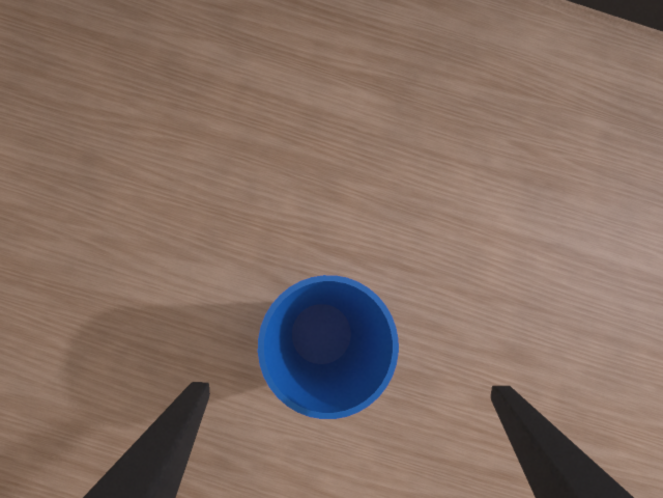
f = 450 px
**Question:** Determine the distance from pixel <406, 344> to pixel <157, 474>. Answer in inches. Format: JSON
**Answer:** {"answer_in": 9.1}

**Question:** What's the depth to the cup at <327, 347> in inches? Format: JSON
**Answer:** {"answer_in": 12.4}

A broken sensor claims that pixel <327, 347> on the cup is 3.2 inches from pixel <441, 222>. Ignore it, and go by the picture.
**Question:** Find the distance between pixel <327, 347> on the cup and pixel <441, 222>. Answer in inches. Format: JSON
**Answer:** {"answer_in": 4.9}

